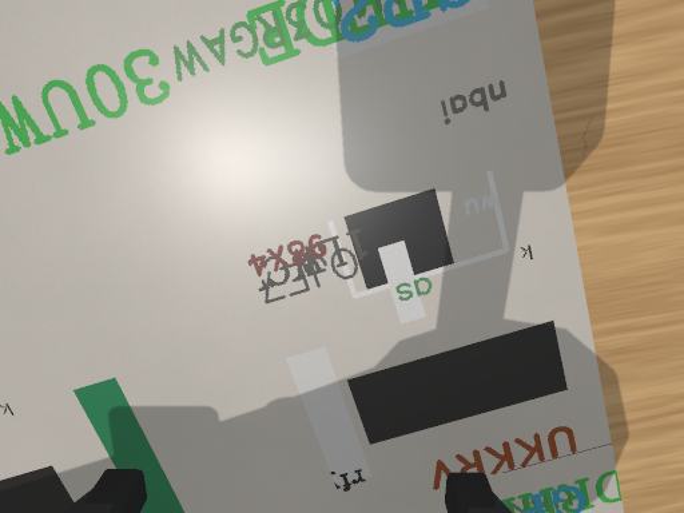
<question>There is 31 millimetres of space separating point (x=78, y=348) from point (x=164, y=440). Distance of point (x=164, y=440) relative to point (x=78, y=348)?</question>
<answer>31 millimetres</answer>
